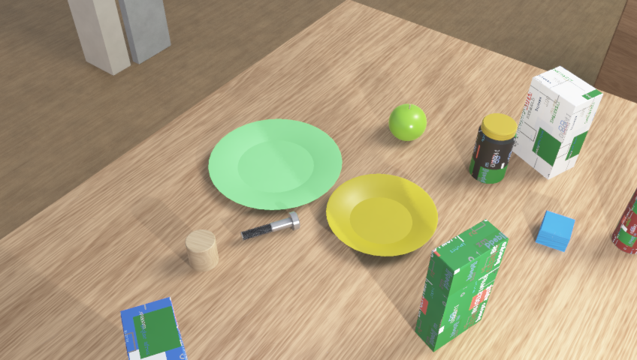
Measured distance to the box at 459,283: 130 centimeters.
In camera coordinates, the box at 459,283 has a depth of 130 centimeters.
